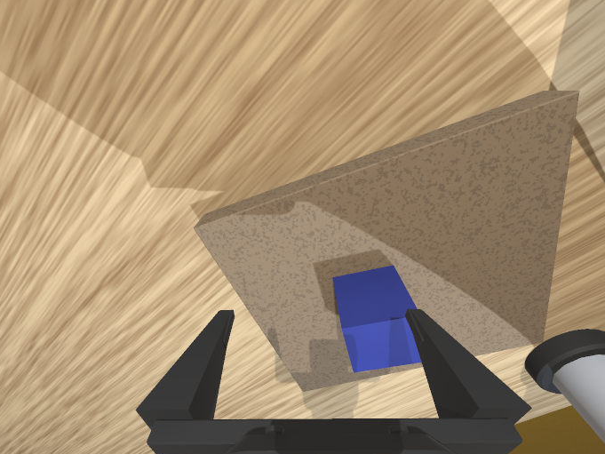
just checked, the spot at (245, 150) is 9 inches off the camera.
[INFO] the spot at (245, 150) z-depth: 9 inches
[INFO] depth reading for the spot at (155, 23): 7 inches
